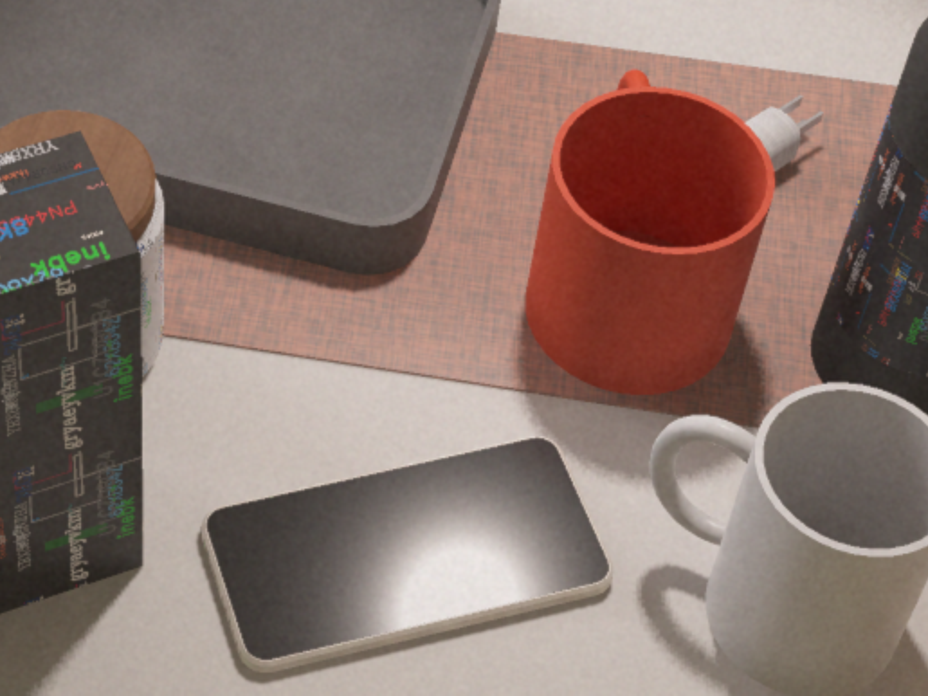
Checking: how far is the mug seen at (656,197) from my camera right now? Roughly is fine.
Around 105cm
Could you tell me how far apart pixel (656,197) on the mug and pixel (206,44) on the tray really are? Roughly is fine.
Around 23cm
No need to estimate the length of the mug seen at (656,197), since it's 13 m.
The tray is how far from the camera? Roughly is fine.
Around 116cm
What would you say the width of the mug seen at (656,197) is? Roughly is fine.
Around 9cm
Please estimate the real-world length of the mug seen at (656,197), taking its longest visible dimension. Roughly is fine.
That 13 m doesn't fit this picture. I'd estimate 13cm.
